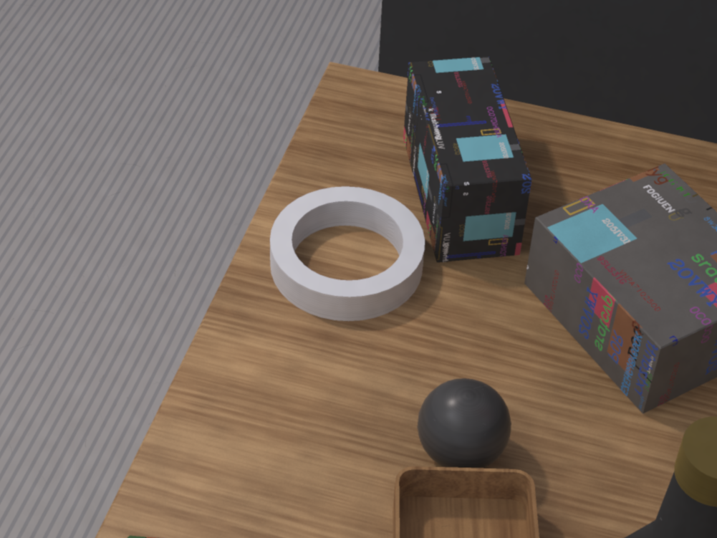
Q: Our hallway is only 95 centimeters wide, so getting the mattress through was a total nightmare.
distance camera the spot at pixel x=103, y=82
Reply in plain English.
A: The spot at pixel x=103, y=82 sits about 237 centimeters away.
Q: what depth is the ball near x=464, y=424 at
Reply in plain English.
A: It's about 89 centimeters away.
